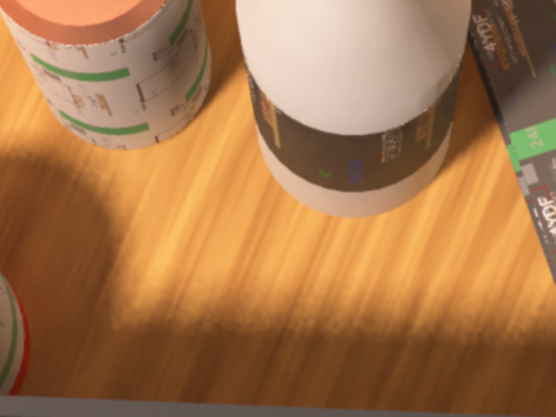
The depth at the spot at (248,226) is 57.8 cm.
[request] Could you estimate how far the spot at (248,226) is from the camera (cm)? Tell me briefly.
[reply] Depth: 57.8 cm.
